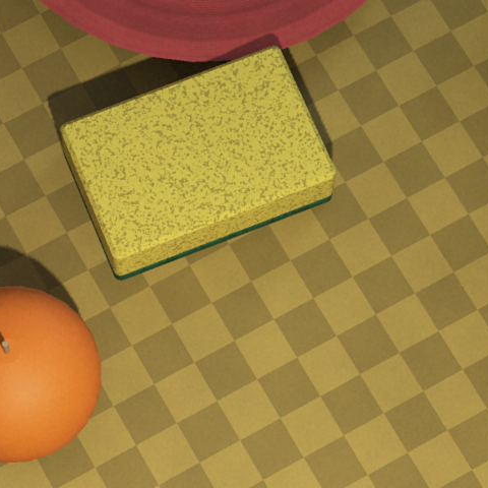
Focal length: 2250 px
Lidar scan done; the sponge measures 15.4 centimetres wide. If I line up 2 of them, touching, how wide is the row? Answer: 30.8 centimetres
